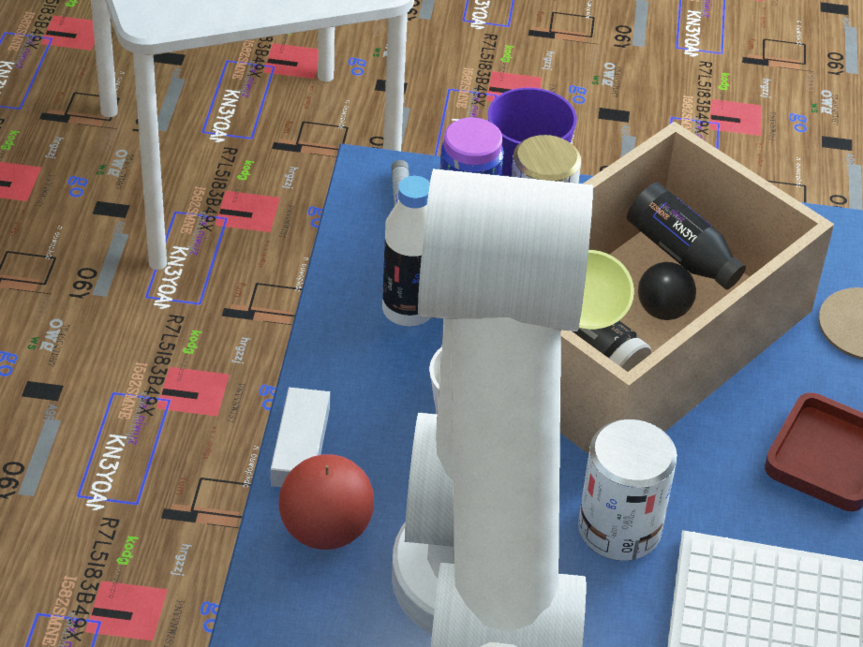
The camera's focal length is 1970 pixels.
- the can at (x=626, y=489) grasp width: 7 cm
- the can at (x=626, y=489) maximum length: 13 cm
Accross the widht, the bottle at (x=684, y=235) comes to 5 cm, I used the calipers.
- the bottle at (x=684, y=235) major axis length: 14 cm
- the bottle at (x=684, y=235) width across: 5 cm
